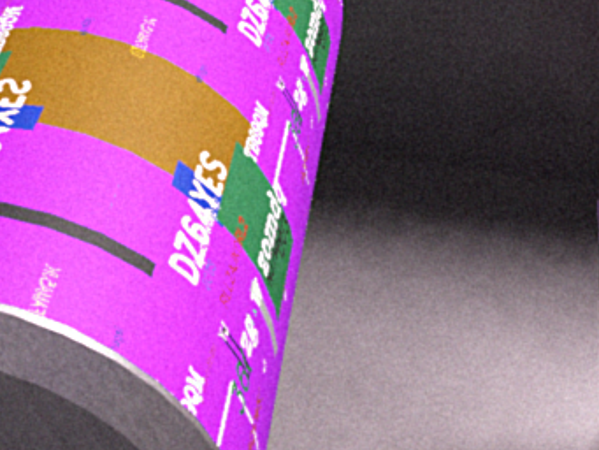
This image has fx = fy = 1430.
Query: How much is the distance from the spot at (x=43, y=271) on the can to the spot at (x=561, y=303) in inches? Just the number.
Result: 8.6
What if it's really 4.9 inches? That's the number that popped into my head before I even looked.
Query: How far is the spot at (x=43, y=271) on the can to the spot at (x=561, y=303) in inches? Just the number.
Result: 8.6
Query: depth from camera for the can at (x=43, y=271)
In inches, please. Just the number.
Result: 5.9
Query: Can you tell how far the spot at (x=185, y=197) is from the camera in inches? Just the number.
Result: 6.7
